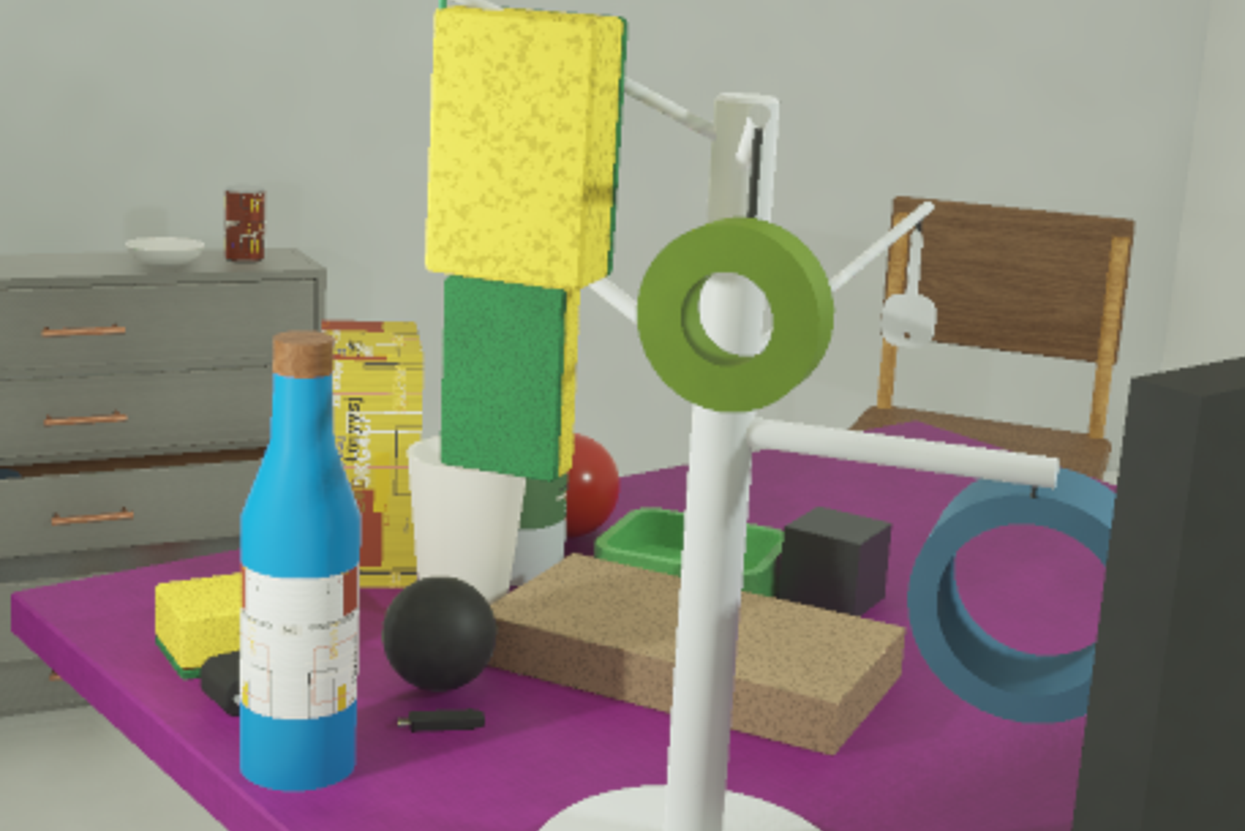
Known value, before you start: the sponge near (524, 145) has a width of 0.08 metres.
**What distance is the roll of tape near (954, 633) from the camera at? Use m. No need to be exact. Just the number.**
0.81

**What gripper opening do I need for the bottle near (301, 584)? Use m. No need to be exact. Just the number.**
0.06

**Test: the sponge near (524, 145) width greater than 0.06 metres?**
Yep.

